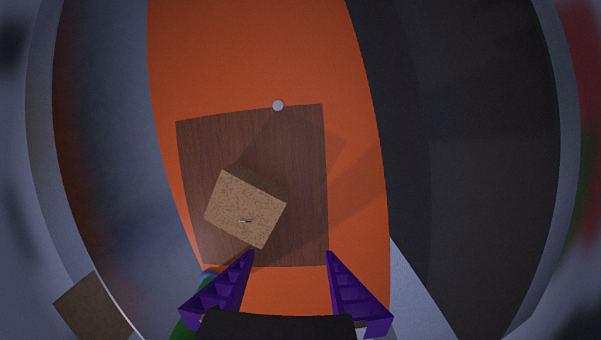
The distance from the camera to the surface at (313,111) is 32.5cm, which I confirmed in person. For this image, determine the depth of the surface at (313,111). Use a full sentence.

The distance from the camera to the surface at (313,111) is 32.5cm.

